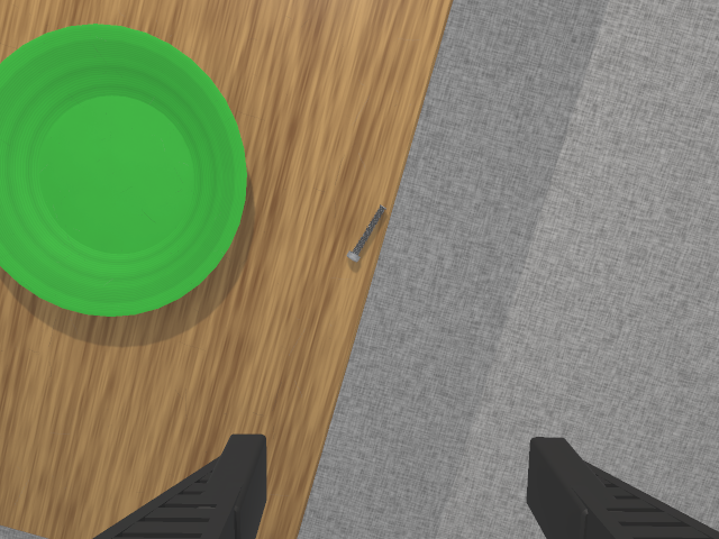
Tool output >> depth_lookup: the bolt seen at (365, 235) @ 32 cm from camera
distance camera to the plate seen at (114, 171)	32.1 cm
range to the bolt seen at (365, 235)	32 cm
